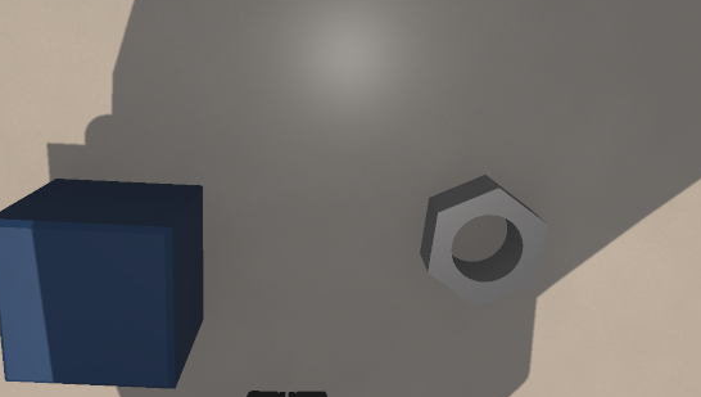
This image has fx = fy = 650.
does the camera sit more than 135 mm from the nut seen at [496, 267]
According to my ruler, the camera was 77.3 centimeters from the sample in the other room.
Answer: Yep
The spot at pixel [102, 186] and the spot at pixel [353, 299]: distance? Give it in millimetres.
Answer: About 69 mm
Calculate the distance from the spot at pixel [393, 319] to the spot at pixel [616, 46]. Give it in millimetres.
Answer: About 86 mm
